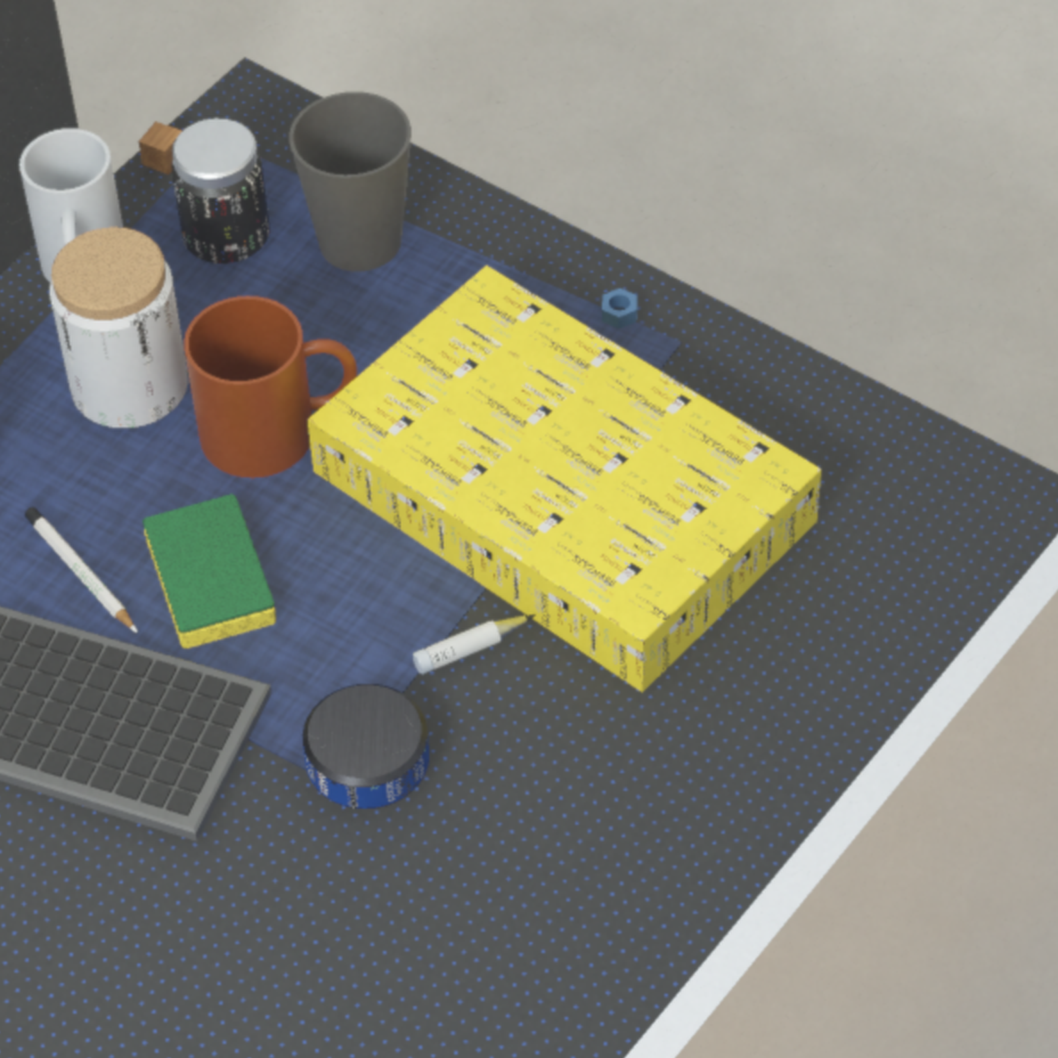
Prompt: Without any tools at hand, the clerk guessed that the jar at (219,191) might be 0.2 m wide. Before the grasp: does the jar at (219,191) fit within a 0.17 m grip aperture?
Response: Yep

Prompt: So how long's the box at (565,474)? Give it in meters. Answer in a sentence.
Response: I'd put the box at (565,474) at 0.32 m.

